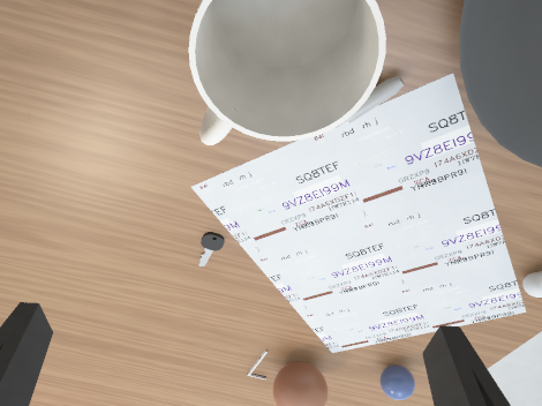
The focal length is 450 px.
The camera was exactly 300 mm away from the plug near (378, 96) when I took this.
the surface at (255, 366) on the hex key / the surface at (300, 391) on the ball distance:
76 mm
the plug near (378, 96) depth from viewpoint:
300 mm
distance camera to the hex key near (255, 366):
564 mm
